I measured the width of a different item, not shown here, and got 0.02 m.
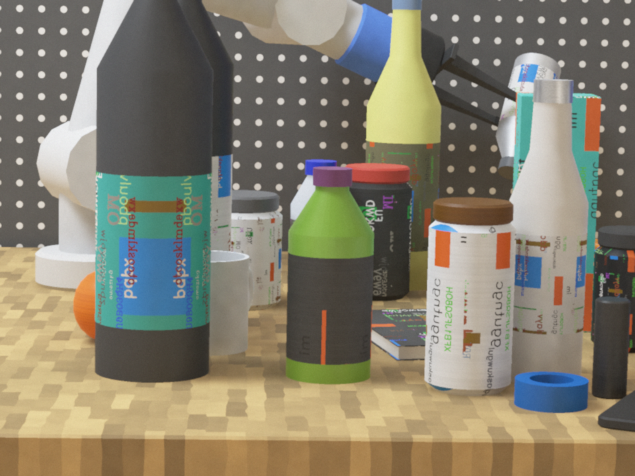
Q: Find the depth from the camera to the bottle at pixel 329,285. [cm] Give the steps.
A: Actual span ~ 6.4 cm
Opposite edges: (288, 274), (372, 276)
Span in pixels = sqrt((372 - 288)**2 + (276 - 274)**2) = 84 px
Focal length ~ 1740 px
Distance from the camera = focal length * actual span / span in pixels = 1740 * 6.4 / 84 = 132.6 cm
